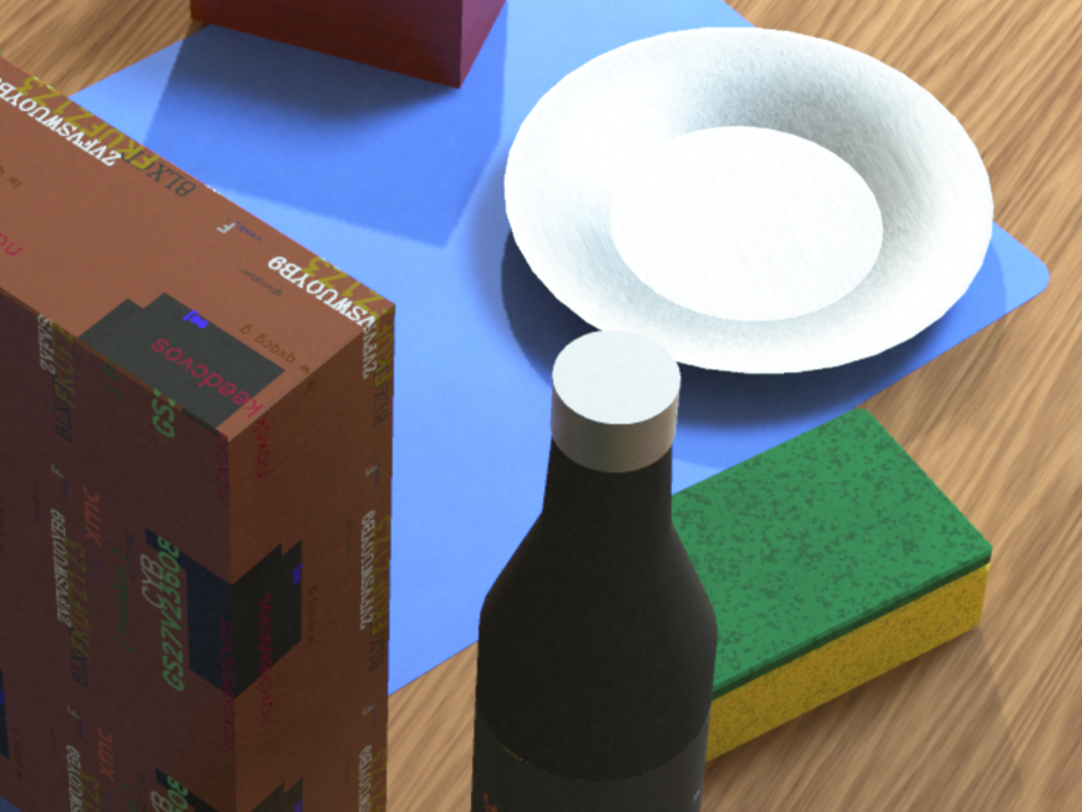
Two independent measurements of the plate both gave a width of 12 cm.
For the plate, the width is 12 cm.
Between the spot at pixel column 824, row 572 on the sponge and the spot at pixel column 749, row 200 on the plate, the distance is 14.4 cm.
